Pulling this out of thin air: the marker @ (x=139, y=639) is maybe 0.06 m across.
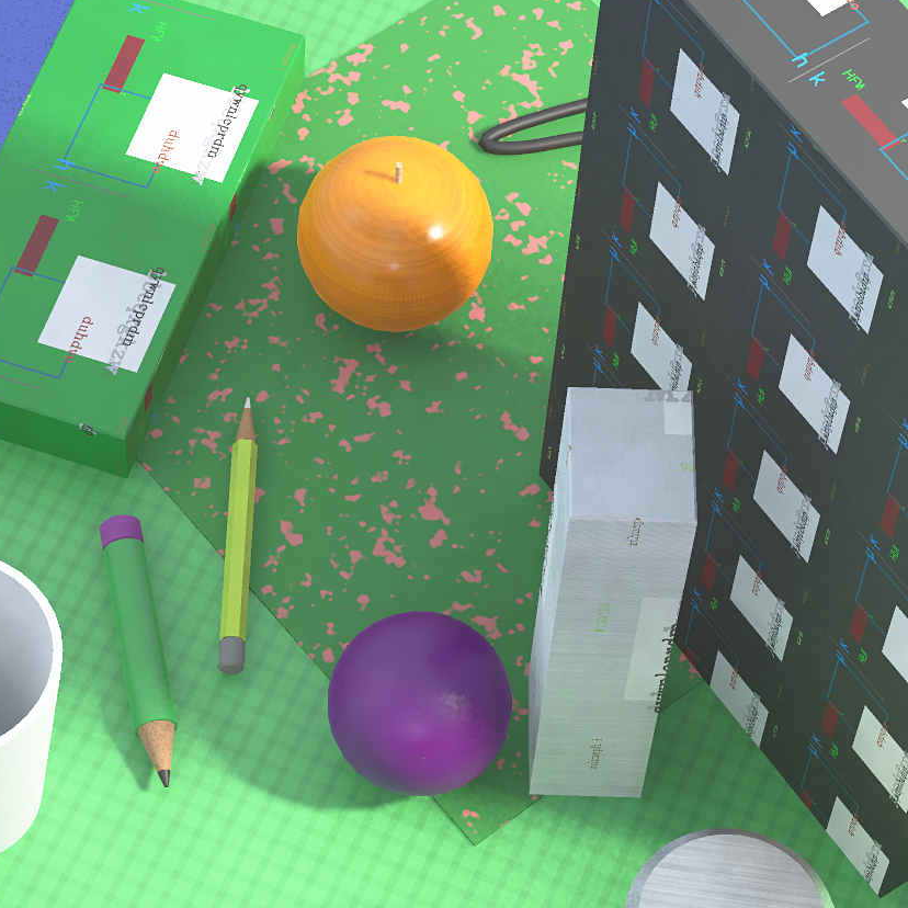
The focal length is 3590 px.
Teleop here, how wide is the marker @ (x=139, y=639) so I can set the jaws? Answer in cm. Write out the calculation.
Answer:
Distance ≈ 126.9 cm
Opposite edges: (121, 654), (162, 647)
Size in the image = sqrt((162 - 121)^2 + (654 - 647)^2) = 42 px
Real size = distance * size in the image / focal length = 126.9 * 42 / 3590 = 1.5 cm
